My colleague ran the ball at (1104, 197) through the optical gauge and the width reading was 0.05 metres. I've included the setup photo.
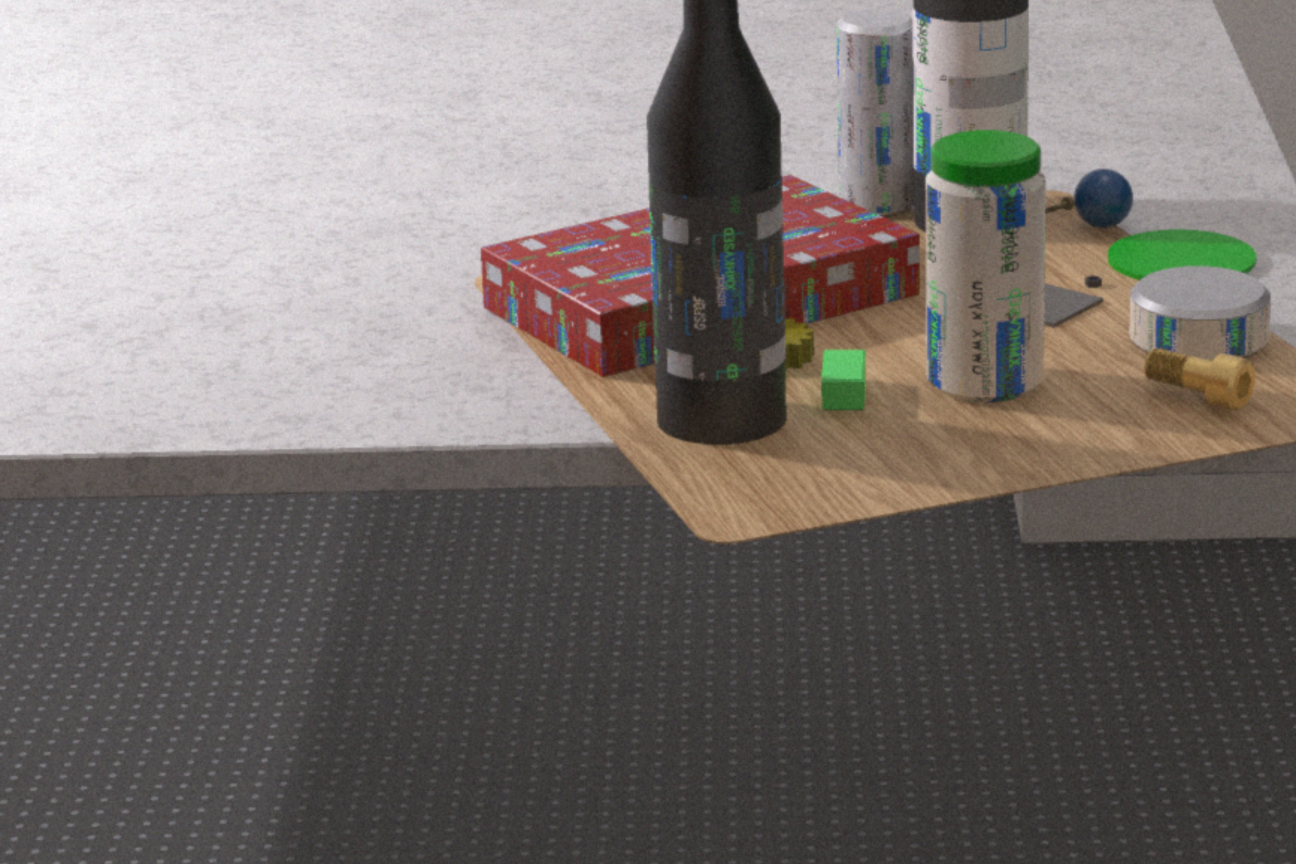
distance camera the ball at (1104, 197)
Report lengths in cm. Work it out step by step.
Real span ~ 5.0 cm, as given
Opposite edges: (1074, 198), (1132, 198)
Span in the image = 1132 - 1074 = 58 px
Focal length ~ 3490 px
Depth = focal length * real span / span in the image = 3490 * 5.0 / 58 = 300.9 cm
